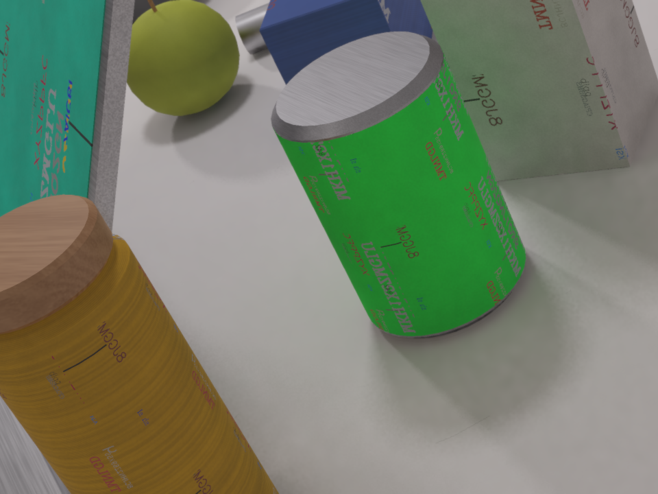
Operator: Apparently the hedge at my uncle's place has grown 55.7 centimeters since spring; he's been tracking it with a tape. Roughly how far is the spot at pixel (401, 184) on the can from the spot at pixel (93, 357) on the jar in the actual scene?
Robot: About 14.7 centimeters
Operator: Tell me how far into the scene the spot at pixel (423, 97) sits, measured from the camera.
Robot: About 51.8 centimeters
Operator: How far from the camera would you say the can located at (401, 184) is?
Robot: About 52.7 centimeters
